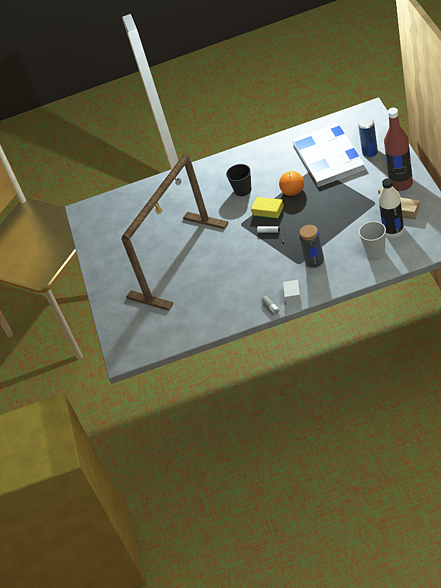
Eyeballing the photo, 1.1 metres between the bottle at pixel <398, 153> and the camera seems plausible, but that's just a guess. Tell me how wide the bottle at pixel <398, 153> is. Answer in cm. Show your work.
Depth ≈ 334.8 cm
Edges: (385, 150), (409, 147)
Apparent size = √((409 - 385)² + (150 - 147)²) = 24 px
Focal length ≈ 1070 px
True size = depth × apparent size / focal length = 334.8 × 24 / 1070 = 7.5 cm
